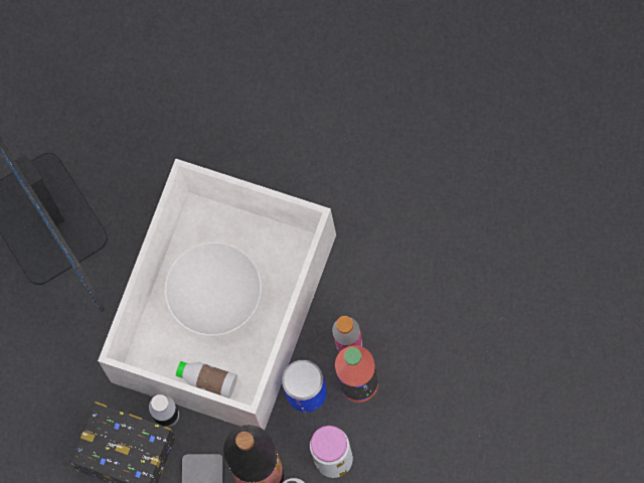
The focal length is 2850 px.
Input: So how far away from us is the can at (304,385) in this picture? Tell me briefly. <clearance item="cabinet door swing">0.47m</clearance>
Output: 5.1m, roughly.
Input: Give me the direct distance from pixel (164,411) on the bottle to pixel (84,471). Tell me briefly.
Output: About 0.2m, straight-line.
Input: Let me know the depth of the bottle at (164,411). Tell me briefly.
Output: It's 5.2m away.
